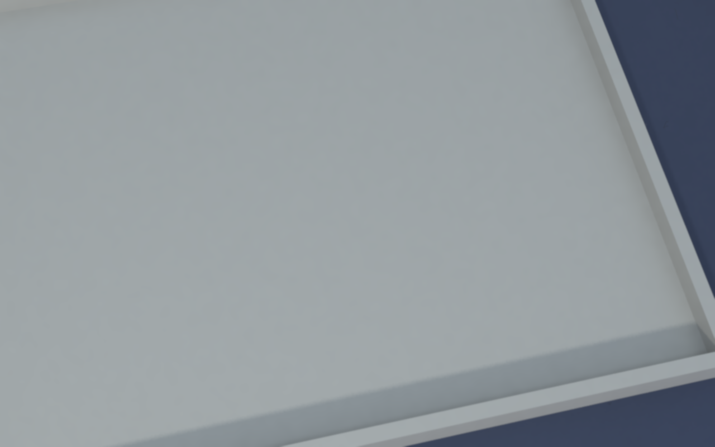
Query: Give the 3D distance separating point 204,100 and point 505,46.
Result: About 108 millimeters.
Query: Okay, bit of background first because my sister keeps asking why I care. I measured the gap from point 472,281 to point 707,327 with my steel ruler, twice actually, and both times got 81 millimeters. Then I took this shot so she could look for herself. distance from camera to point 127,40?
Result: The depth is 443 millimeters.
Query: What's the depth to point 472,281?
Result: It's 405 millimeters away.
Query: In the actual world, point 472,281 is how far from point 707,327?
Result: It's 81 millimeters.
